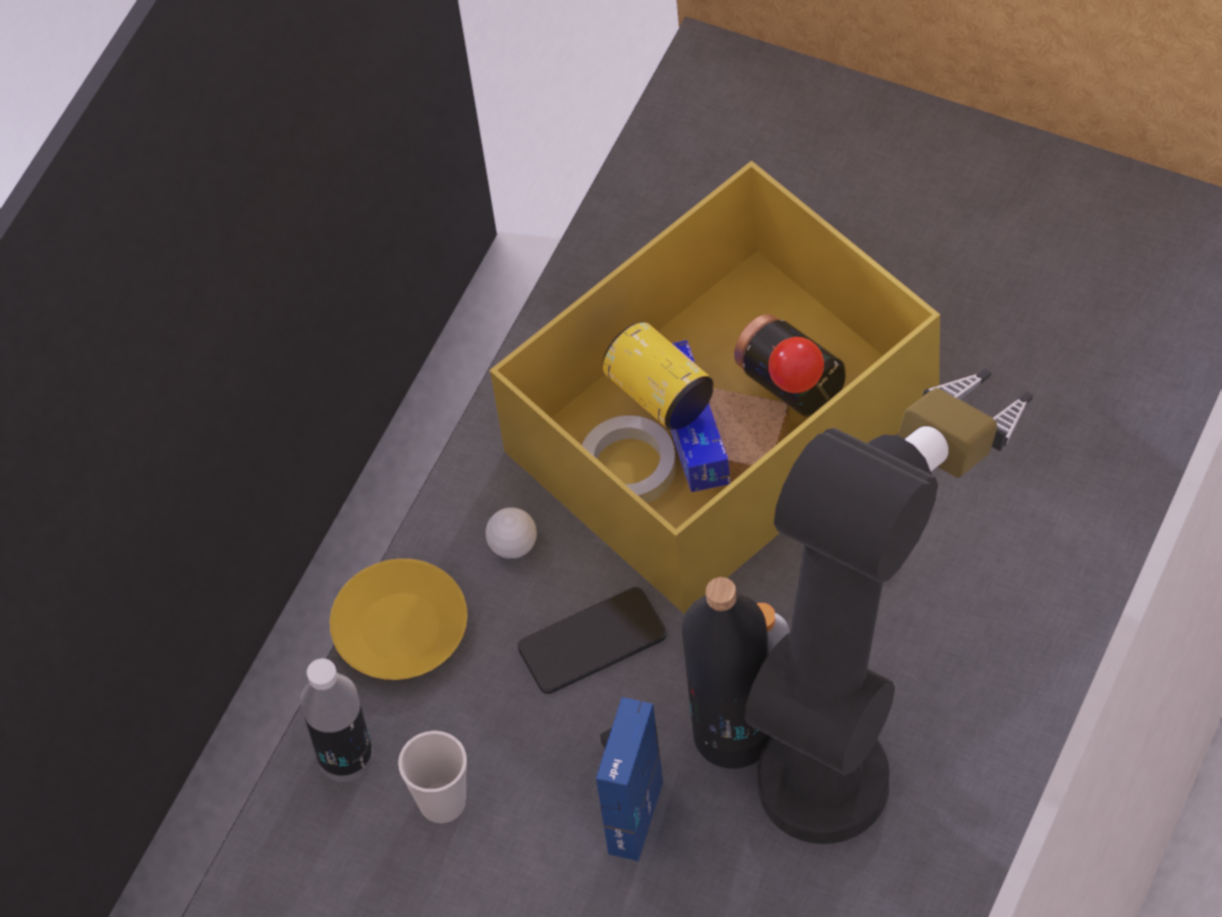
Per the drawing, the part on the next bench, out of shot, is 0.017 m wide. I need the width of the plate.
0.15 m
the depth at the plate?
4.1 m
